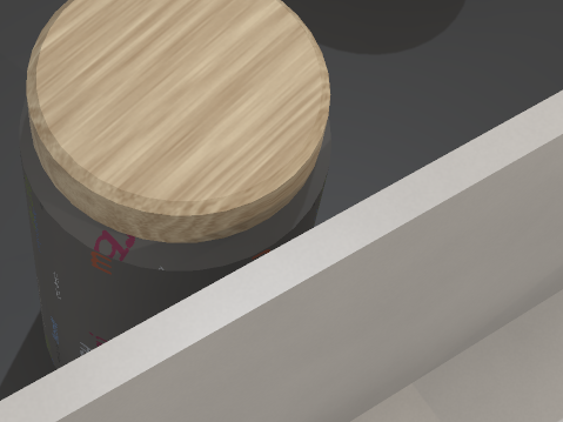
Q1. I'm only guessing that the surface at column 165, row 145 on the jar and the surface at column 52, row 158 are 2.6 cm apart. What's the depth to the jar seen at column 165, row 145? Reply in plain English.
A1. It's roughly 26 cm from the lens.

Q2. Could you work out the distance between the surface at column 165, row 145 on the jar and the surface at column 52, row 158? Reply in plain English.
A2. They're about 2.2 cm apart.

